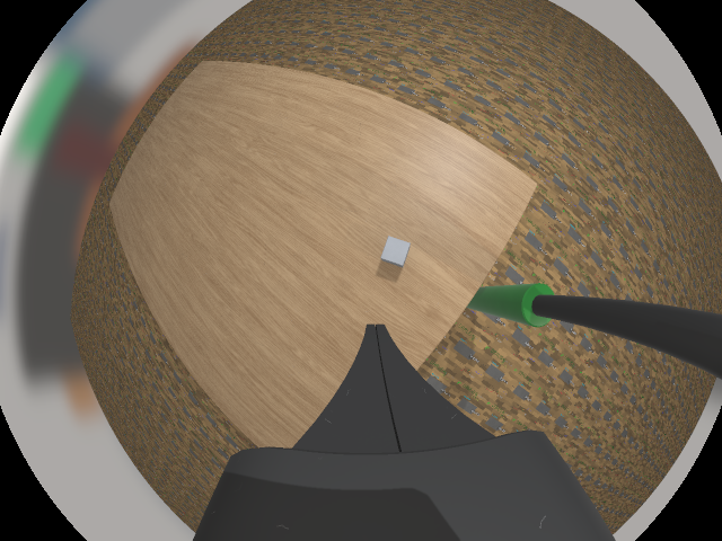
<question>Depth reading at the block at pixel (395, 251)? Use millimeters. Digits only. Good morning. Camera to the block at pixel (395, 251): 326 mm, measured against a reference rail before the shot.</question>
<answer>326</answer>
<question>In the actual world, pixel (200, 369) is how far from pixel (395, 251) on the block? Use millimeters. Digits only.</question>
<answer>476</answer>
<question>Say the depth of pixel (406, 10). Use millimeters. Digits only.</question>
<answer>936</answer>
